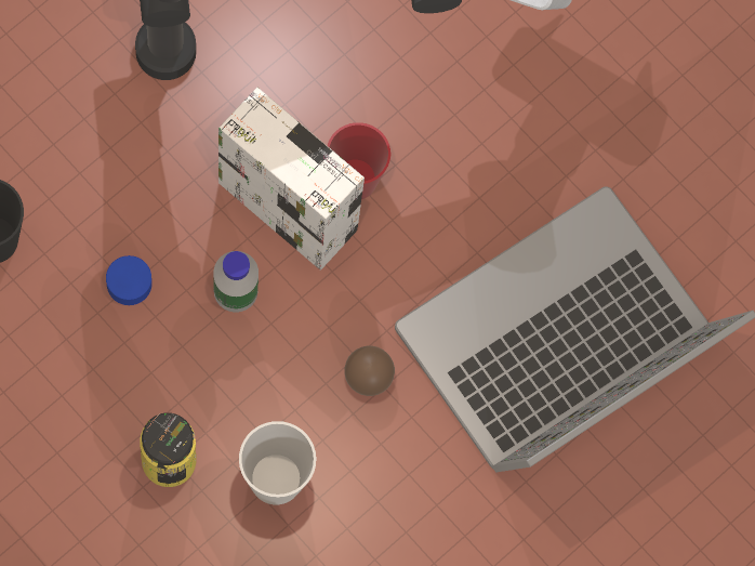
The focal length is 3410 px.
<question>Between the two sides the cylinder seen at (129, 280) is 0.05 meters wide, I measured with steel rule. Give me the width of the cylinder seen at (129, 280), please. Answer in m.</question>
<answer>That's given as 0.05 meters.</answer>
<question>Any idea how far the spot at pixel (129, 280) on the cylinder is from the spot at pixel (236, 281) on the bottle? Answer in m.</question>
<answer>Straight line: 0.14 meters.</answer>
